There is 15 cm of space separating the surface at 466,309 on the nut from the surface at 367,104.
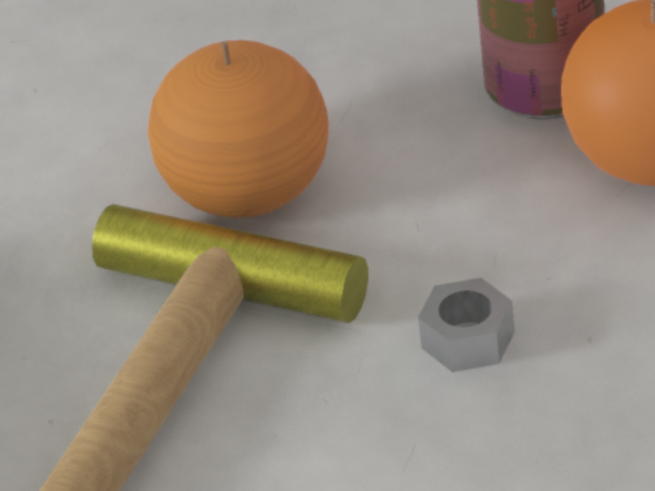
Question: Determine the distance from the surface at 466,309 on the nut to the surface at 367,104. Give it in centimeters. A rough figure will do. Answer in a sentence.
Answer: A straight line from the surface at 466,309 on the nut to the surface at 367,104 would be 15 cm long.

